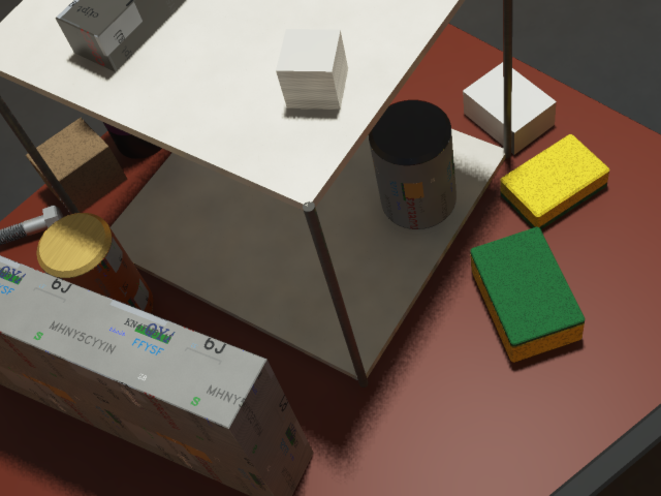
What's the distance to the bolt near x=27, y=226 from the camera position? About 95.7 centimetres
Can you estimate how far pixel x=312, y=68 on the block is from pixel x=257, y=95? About 6.1 centimetres
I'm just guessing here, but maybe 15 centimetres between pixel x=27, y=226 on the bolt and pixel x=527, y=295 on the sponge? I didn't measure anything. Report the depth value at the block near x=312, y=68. About 60.7 centimetres
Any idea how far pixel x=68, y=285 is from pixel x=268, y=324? About 21.6 centimetres
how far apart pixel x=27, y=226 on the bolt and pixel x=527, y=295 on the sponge About 50.6 centimetres
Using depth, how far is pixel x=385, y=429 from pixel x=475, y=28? About 148.2 centimetres
